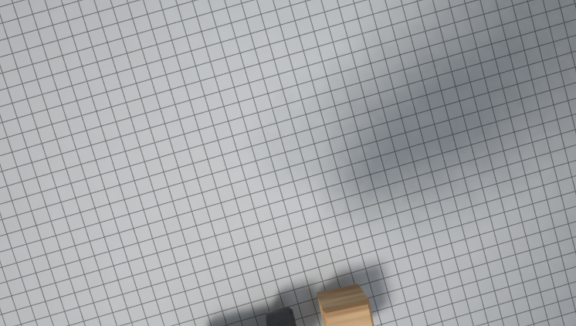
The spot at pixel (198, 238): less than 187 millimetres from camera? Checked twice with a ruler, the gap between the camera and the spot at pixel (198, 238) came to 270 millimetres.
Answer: No.
